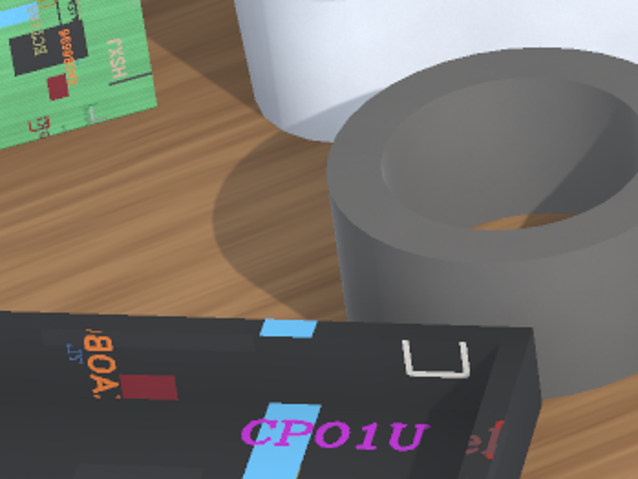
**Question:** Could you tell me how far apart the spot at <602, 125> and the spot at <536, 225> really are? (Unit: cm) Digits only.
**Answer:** 4

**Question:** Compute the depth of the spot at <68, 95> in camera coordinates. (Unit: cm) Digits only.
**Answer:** 188

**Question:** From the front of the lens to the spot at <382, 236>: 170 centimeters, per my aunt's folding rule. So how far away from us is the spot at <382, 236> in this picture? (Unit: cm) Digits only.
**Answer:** 170

